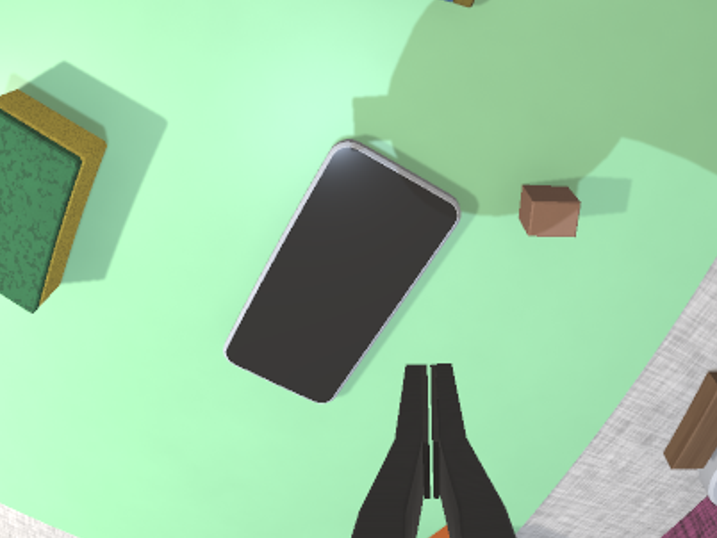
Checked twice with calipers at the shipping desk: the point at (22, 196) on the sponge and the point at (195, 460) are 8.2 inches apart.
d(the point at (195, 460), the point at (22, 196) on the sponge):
8.2 inches
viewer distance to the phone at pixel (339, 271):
11 inches
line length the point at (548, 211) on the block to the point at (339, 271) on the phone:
4.1 inches
